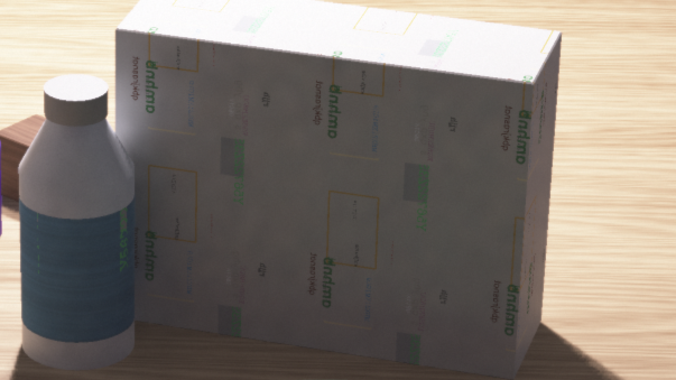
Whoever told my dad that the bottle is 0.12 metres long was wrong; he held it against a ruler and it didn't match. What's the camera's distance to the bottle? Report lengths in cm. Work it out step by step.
Real span ≈ 14.1 cm
Endpoints: (76, 74), (76, 369)
Span in pixels = 369 − 74 = 295 px
Focal length ≈ 3190 px
Distance from the camera = focal length × real span / span in pixels = 3190 × 14.1 / 295 = 152.5 cm
